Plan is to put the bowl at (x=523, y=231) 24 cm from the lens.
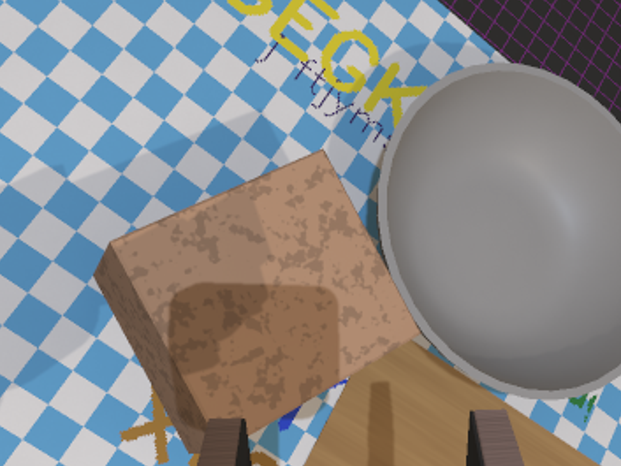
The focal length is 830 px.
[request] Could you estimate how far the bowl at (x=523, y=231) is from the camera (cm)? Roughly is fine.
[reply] 30 cm
